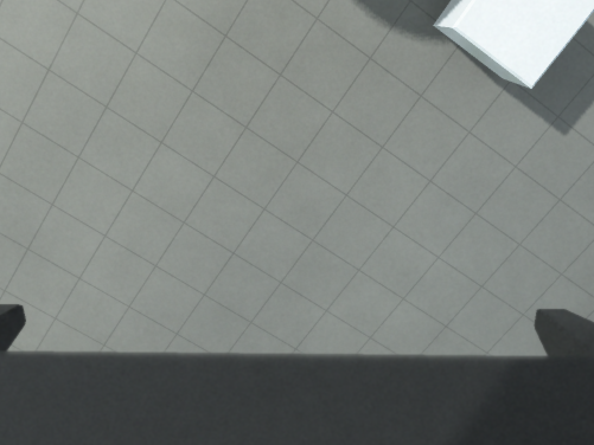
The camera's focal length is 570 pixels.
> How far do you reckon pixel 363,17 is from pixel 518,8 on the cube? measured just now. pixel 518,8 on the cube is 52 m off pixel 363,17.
That 52 m doesn't fit this picture. I'd estimate 52 millimeters.
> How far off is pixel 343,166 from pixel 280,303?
63 millimeters.
